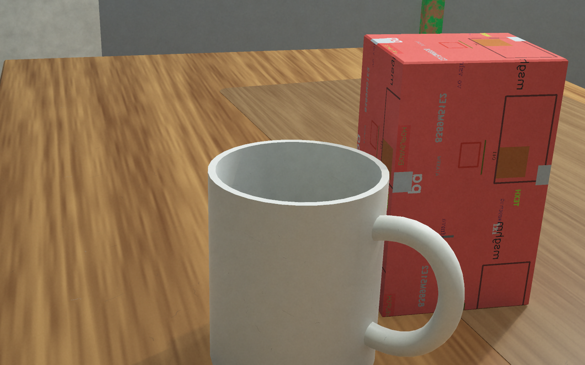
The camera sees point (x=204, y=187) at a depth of 513 mm.
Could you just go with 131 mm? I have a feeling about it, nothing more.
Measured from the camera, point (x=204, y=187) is 513 mm away.
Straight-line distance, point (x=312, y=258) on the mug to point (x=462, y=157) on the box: 98 mm.
